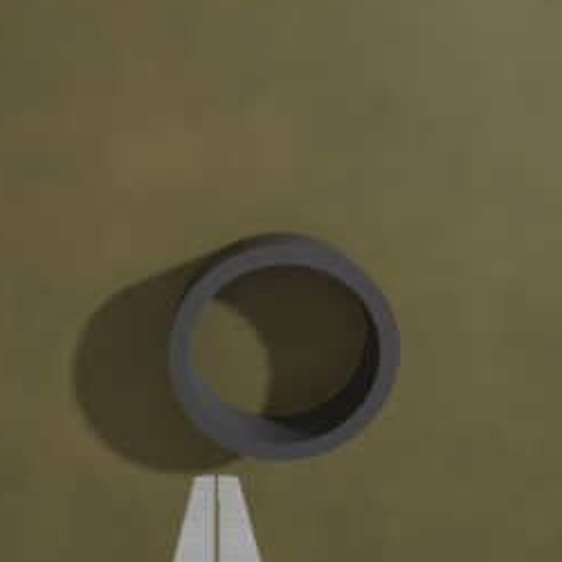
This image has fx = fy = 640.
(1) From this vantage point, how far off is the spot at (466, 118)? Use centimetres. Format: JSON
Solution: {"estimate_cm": 26.1}
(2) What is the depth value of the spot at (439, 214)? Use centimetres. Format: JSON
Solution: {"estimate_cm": 27}
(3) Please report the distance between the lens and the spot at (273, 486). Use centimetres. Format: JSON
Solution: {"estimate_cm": 29.5}
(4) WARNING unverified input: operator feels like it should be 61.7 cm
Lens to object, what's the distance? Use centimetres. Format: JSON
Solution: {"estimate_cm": 29.5}
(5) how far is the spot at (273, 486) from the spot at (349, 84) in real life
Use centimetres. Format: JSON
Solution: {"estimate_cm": 17.9}
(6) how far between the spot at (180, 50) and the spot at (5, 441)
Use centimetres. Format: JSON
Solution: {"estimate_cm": 18.7}
